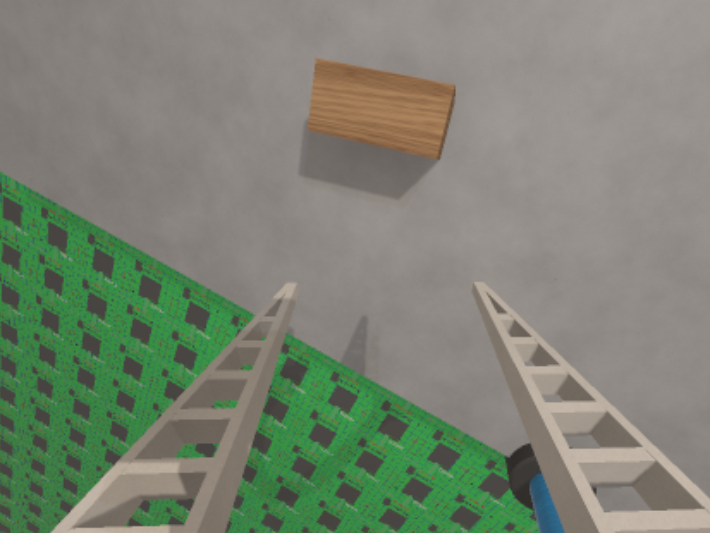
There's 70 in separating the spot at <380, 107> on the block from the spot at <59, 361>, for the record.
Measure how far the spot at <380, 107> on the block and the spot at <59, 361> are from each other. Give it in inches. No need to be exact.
70 in.
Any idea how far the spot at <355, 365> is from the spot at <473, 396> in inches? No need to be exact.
5 in.
